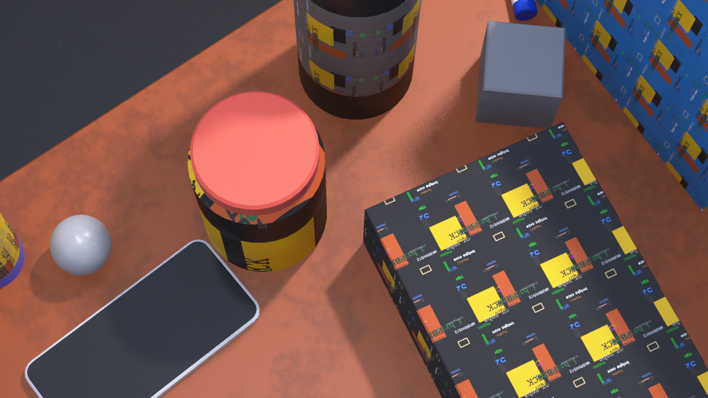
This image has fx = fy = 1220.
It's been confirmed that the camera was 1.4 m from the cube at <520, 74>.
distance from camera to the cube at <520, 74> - 1.4 m.
